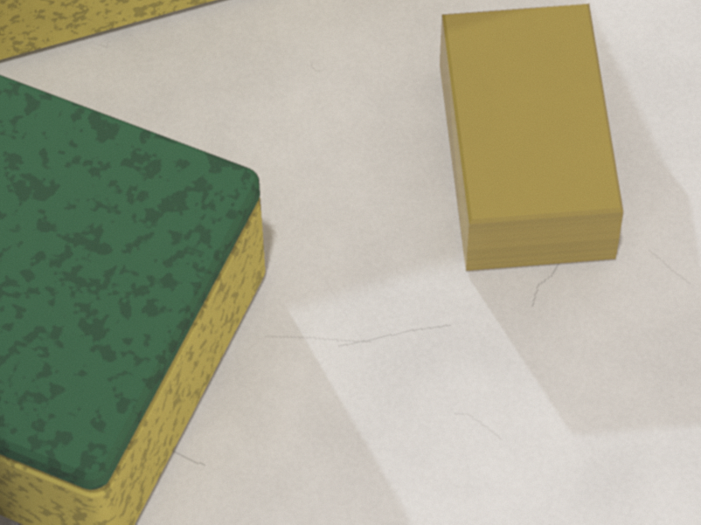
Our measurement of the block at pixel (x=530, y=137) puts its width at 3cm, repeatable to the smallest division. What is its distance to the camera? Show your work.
Physical size = 3.0 cm (given)
Edges: (450, 146), (609, 126)
Size in the image = sqrt((609 - 450)^2 + (146 - 126)^2) = 160 px
Focal length ≈ 2660 px
Distance from the camera = focal length * physical size / size in the image = 2660 * 3.0 / 160 = 49.9 cm
